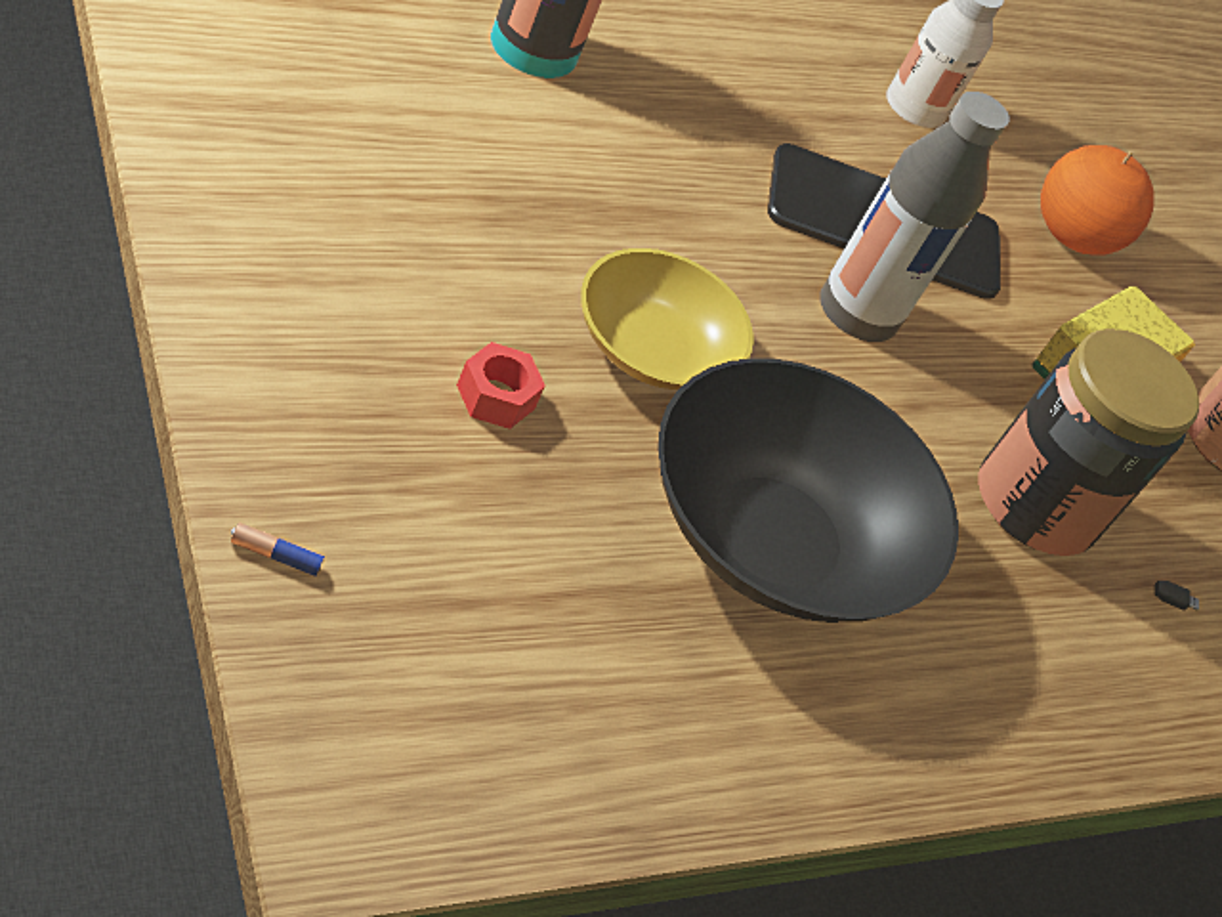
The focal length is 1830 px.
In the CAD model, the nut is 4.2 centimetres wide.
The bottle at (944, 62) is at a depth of 122.9 centimetres.
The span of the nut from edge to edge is 4.2 centimetres.
